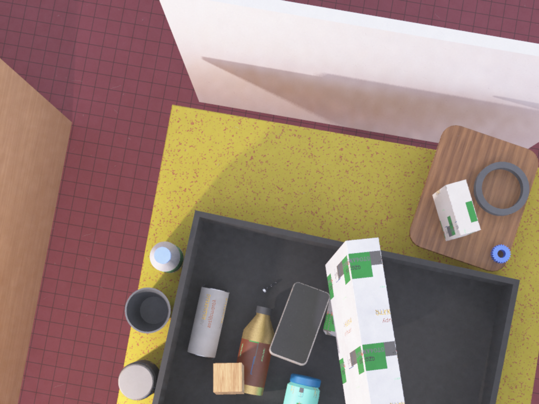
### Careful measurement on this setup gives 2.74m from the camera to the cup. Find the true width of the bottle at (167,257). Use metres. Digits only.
0.07

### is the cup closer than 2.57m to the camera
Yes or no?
No

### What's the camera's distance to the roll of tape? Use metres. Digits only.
2.65

